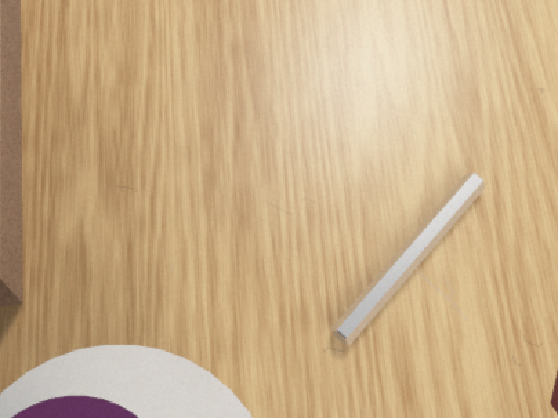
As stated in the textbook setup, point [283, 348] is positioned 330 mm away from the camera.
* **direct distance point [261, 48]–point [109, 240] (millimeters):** 129
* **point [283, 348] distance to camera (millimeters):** 330
